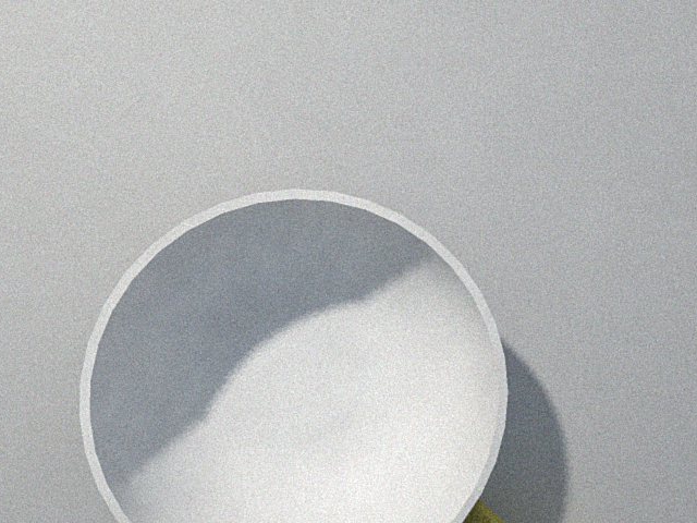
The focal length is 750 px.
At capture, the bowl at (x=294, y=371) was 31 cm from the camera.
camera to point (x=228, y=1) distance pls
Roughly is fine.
30 cm.

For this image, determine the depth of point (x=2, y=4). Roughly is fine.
29 cm.

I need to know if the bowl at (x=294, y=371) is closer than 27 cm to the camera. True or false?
False.

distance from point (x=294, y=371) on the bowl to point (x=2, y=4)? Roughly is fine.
18 cm.

